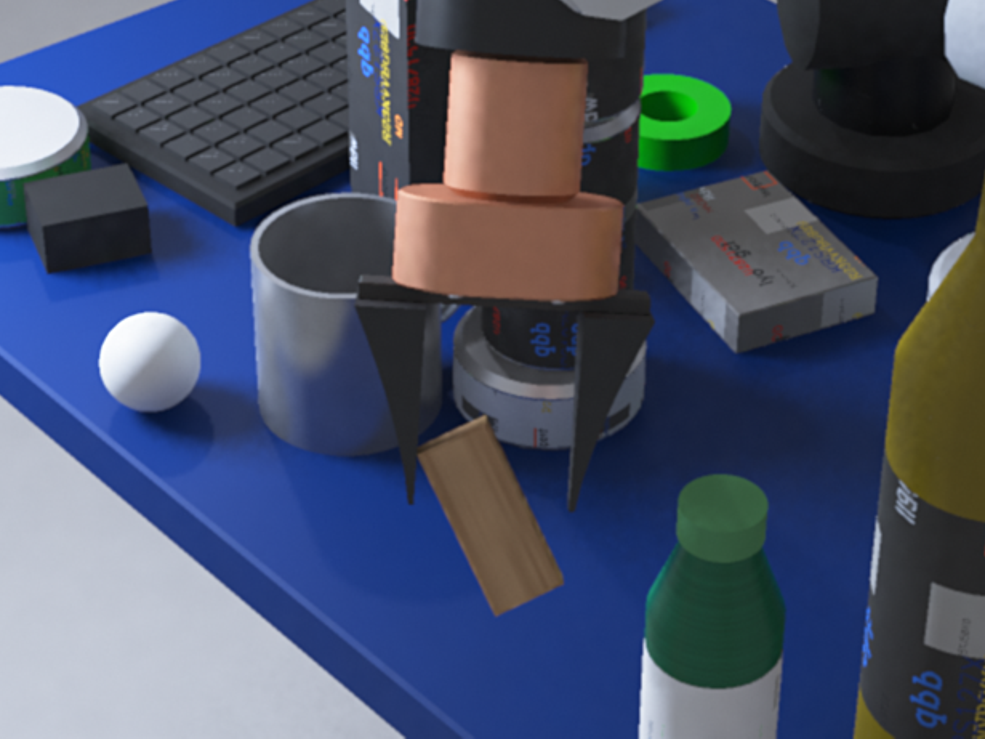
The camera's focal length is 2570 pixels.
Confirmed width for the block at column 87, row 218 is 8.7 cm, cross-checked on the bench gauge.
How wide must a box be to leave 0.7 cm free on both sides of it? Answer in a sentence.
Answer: That comes to 10.1 cm.
